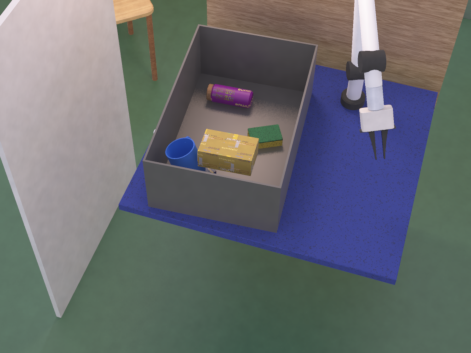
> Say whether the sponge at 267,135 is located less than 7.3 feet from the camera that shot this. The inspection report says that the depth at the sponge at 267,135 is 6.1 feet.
Yes.
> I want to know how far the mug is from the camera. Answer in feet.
5.7
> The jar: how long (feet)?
0.4
